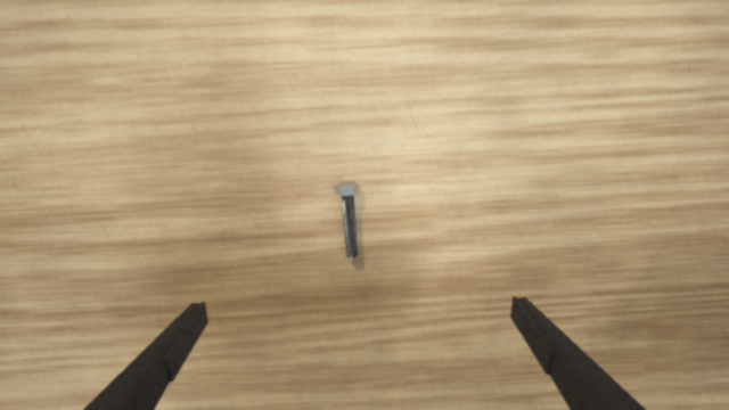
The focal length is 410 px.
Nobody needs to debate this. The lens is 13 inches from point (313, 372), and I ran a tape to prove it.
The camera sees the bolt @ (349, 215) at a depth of 10.8 inches.
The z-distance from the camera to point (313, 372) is 13 inches.
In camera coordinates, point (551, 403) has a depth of 13.5 inches.
